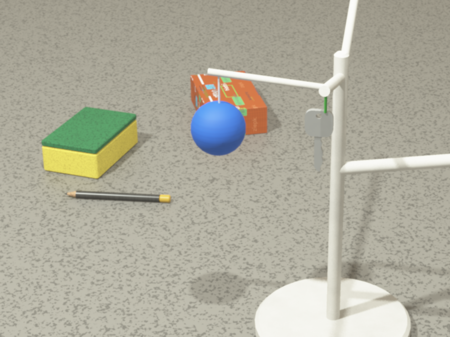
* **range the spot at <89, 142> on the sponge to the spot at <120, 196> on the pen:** 8.2 cm
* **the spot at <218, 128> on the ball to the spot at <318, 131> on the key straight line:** 11.4 cm
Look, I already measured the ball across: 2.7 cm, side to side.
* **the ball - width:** 2.7 cm
